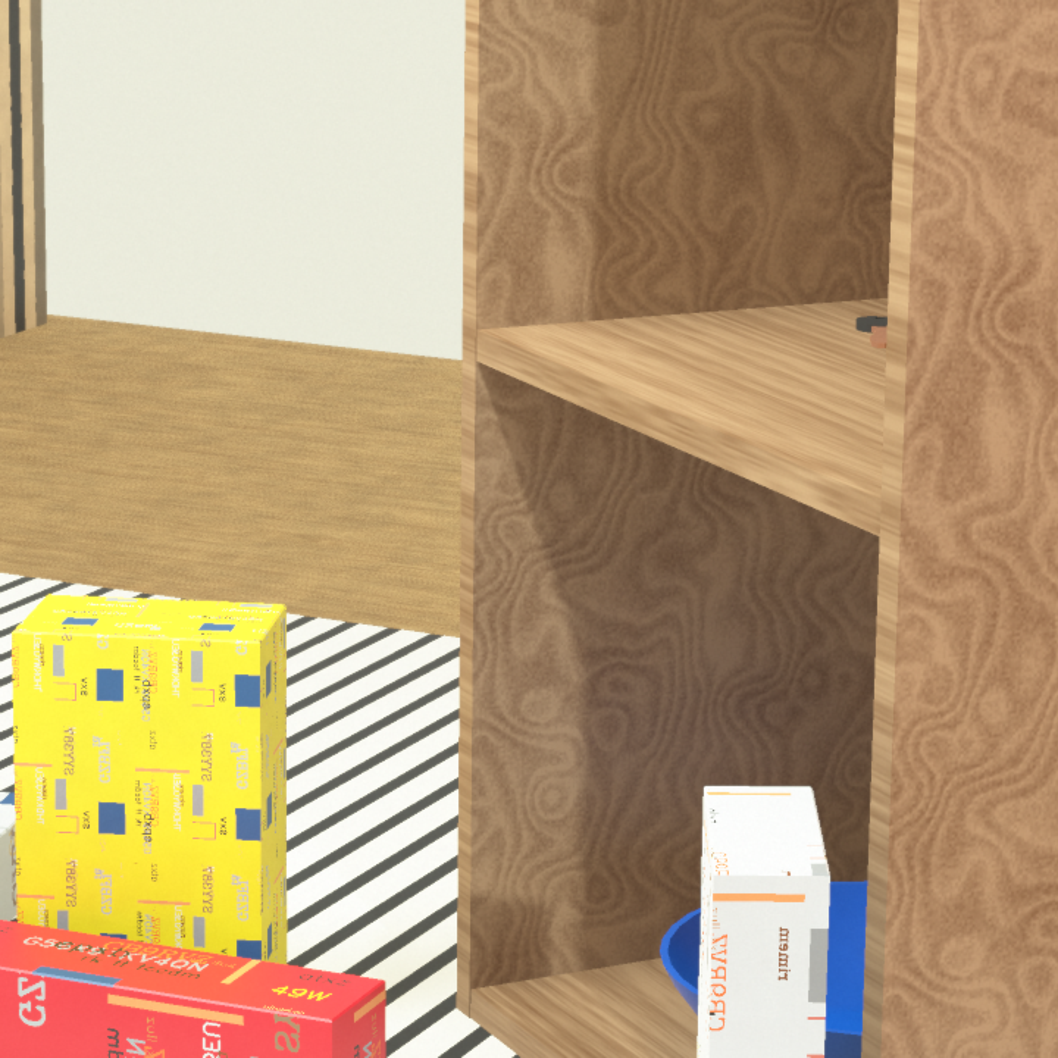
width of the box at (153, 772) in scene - 0.4 ft.
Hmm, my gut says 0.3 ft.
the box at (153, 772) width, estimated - 0.4 ft.
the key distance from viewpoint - 4.9 ft.
